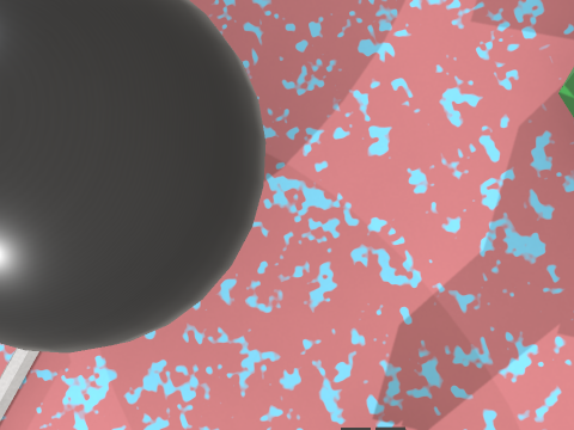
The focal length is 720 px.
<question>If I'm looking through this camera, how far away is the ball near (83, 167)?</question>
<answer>about 9.4 cm</answer>
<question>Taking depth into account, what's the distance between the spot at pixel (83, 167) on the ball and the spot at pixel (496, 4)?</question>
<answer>about 9.6 cm</answer>
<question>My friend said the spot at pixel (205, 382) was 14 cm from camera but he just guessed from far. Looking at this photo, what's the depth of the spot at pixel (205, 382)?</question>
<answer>about 15.2 cm</answer>
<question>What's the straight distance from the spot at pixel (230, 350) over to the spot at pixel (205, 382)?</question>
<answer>about 0.9 cm</answer>
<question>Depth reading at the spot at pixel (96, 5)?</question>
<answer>about 10 cm</answer>
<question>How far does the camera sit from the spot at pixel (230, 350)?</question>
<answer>about 15.2 cm</answer>
